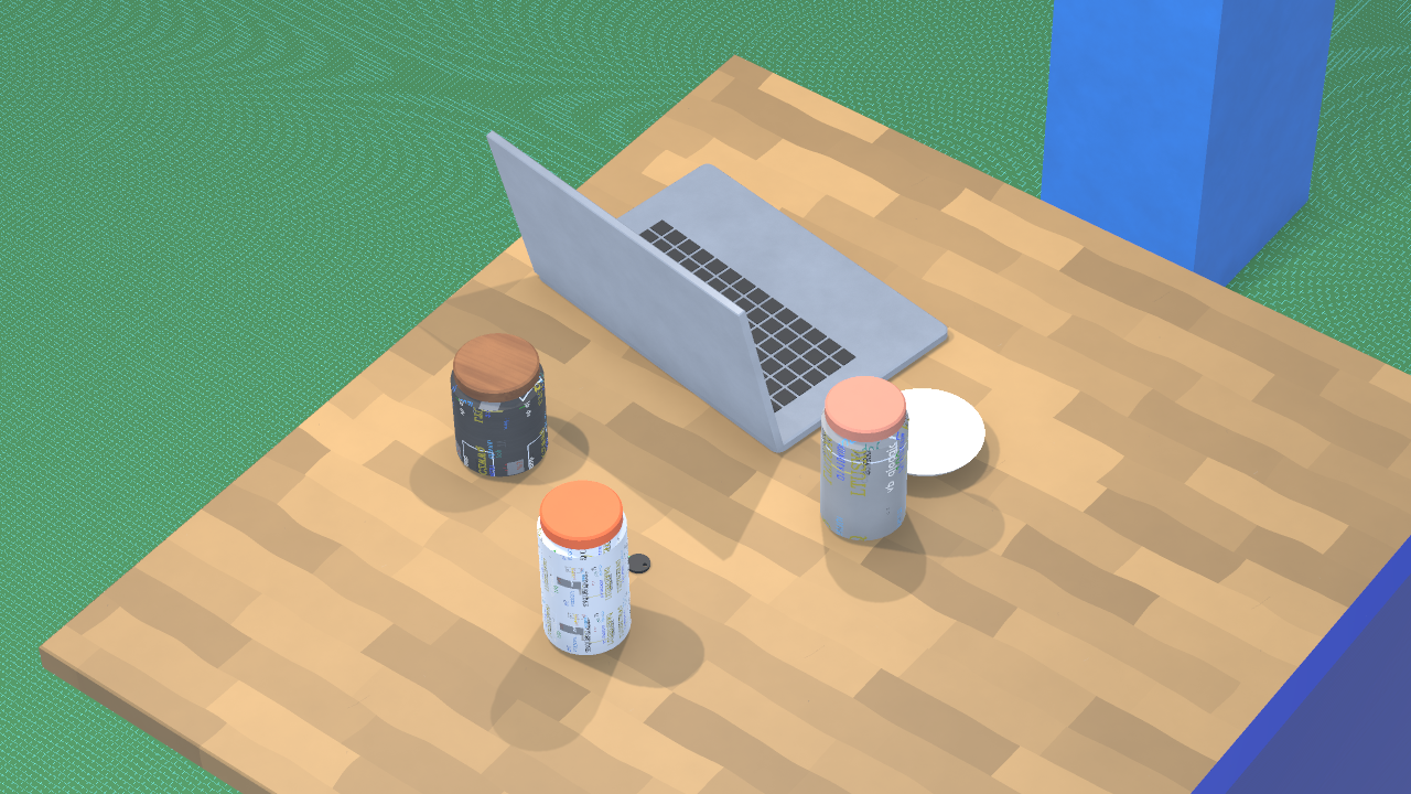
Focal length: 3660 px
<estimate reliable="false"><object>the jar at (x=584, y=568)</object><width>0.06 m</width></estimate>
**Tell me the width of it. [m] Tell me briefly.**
That'd be about 0.07 m.

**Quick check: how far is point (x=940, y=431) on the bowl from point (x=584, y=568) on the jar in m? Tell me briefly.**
They're about 0.43 m apart.

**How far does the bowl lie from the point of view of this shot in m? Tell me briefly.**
About 3.32 m.

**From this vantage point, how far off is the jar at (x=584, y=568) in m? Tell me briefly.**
Around 3.05 m.

